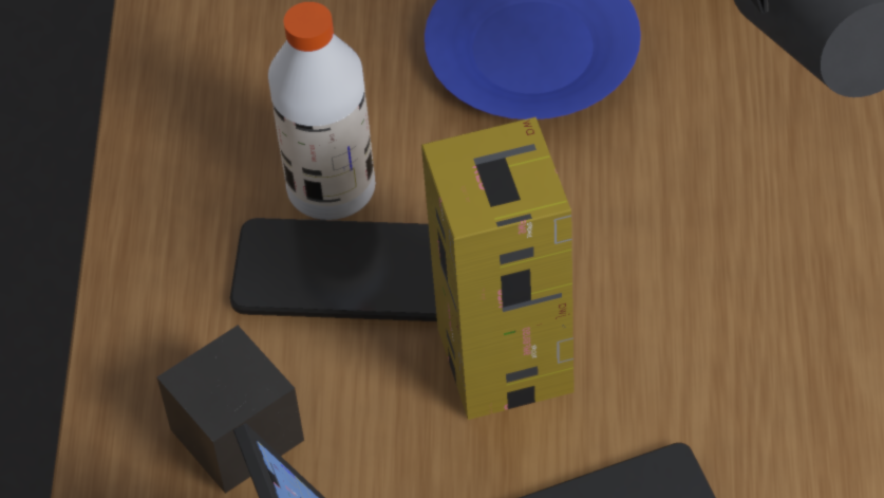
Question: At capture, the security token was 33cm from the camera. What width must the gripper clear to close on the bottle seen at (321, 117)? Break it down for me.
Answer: Depth ~ 160.7 cm
Edges: (275, 116), (365, 105)
Size in pixels = sqrt((365 - 275)**2 + (116 - 105)**2) = 91 px
Focal length ~ 2500 px
Physical size = depth * size in pixels / focal length = 160.7 * 91 / 2500 = 5.8 cm
